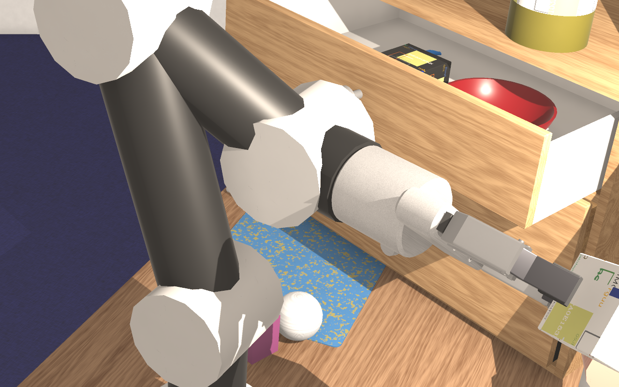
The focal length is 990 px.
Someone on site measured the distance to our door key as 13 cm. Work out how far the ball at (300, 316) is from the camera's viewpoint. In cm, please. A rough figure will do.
112 cm
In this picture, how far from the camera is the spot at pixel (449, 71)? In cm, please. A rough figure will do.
120 cm
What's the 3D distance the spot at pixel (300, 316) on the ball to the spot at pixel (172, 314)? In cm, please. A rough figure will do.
27 cm
